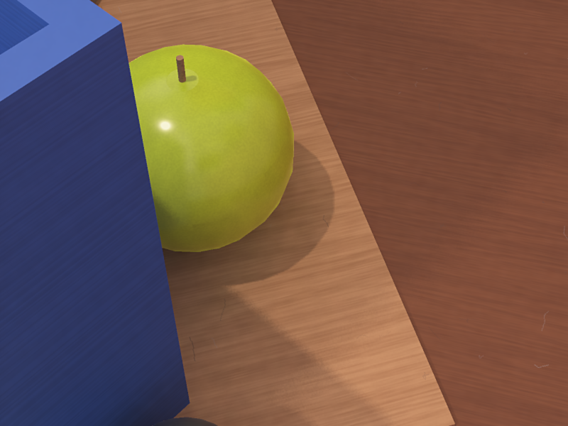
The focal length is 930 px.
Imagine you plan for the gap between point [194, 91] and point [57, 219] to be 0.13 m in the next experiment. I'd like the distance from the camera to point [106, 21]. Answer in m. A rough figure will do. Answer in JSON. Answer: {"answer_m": 0.18}
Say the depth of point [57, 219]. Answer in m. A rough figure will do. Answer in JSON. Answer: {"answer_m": 0.2}
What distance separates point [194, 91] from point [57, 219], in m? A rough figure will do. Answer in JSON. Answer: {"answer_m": 0.12}
